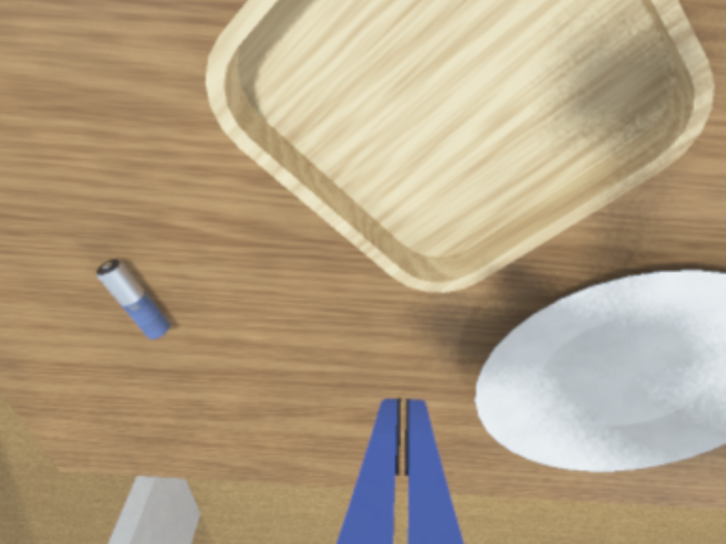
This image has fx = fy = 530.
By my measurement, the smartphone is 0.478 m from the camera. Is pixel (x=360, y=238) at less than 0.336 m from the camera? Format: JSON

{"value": true}

